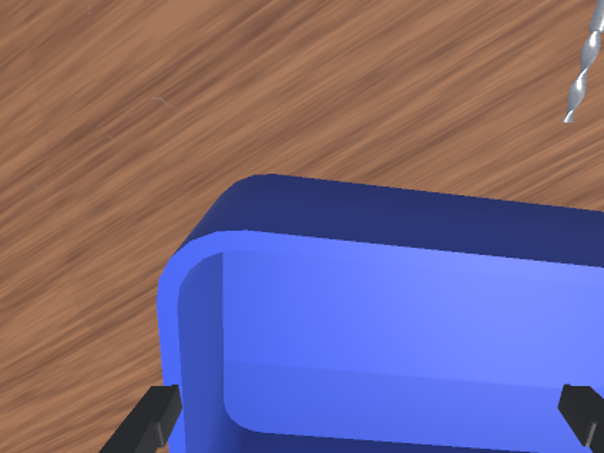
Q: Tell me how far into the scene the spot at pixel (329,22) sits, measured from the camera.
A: It's 180 mm away.
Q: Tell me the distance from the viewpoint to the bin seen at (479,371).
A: 229 mm from the camera.
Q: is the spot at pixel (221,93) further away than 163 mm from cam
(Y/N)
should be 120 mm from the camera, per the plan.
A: Y
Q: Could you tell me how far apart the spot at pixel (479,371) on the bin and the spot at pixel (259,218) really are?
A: About 161 mm.
